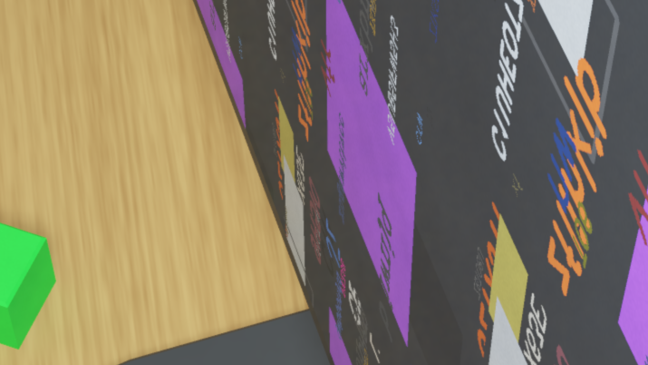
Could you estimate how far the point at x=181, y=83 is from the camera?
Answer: roughly 78.9 centimeters
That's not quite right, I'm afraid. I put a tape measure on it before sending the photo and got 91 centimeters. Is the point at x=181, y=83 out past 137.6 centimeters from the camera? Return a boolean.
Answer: false
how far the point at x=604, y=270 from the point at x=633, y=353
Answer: roughly 1.7 centimeters
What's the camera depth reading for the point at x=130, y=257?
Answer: roughly 85.6 centimeters
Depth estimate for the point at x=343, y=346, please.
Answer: roughly 68.6 centimeters
